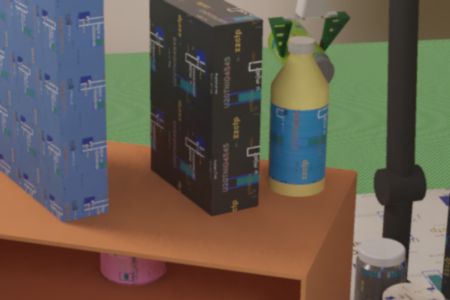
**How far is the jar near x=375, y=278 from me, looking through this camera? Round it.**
171 cm

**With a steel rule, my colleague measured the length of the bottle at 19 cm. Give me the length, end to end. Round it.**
19 cm

